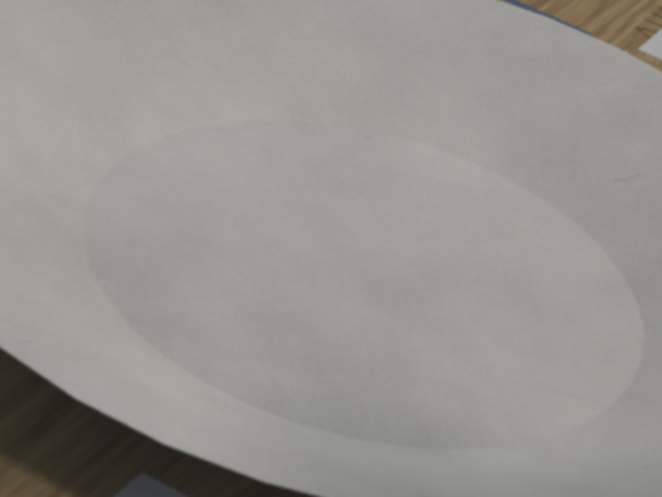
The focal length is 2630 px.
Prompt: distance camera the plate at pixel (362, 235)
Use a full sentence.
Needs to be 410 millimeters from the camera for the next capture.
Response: The range from the camera to the plate at pixel (362, 235) is 495 millimeters.

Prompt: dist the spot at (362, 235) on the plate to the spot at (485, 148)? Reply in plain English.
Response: Straight-line distance, the spot at (362, 235) on the plate to the spot at (485, 148): 47 millimeters.

